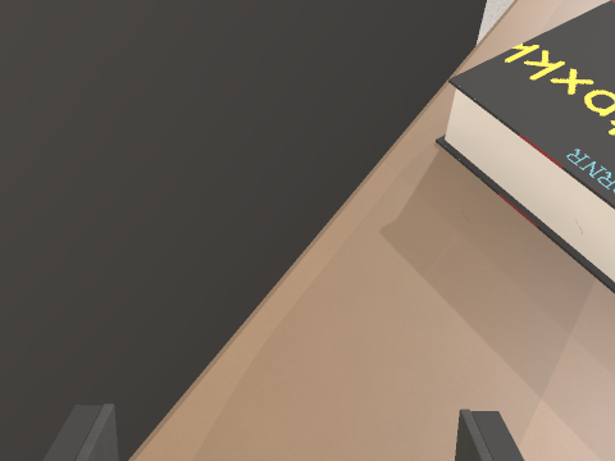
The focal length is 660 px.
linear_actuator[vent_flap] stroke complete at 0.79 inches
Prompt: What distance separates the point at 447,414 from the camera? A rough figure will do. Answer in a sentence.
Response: The distance from the camera to the point at 447,414 is 6 inches.

